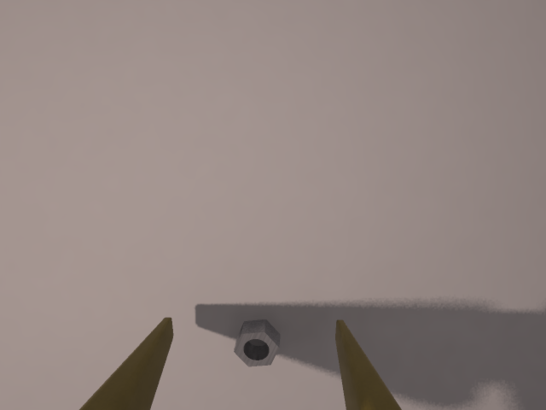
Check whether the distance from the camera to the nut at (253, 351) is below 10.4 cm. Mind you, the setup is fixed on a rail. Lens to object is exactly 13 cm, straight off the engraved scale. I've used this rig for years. no
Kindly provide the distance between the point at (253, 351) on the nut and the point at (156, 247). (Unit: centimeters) 4.6 cm
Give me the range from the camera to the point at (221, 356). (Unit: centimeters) That's 13.5 cm.
